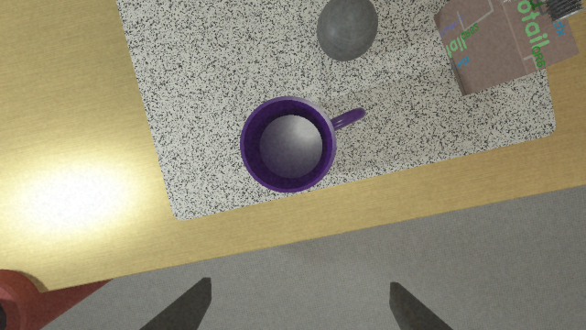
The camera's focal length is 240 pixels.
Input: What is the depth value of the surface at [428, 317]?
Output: Seen from the camera, the surface at [428, 317] lies at a depth of 7.5 cm.
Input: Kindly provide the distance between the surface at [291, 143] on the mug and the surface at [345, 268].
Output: Straight-line distance, the surface at [291, 143] on the mug to the surface at [345, 268]: 83.7 cm.
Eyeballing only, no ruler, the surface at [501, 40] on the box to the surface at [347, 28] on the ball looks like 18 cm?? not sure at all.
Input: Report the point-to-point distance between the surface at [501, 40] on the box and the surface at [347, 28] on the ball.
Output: A string stretched from the surface at [501, 40] on the box to the surface at [347, 28] on the ball would measure 12.2 cm.
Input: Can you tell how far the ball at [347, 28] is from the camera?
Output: Relative to the camera, the ball at [347, 28] sits at a depth of 20.5 cm.
